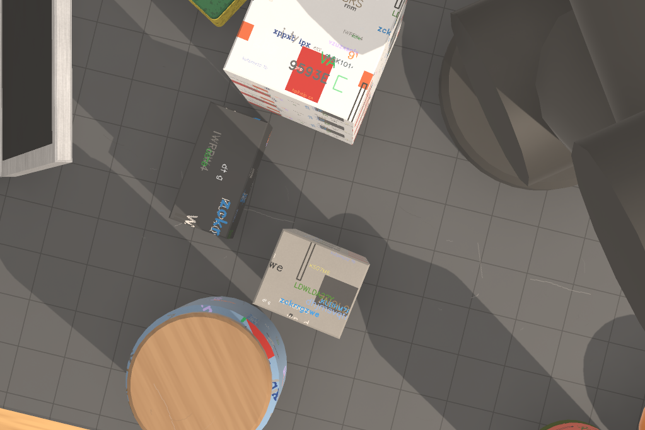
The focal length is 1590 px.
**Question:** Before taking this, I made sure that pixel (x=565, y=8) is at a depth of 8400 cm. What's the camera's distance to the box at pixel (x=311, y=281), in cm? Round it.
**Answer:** 75 cm

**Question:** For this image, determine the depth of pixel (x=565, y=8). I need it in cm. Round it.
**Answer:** About 72 cm, going by the photo. Is 8400 cm a typo?

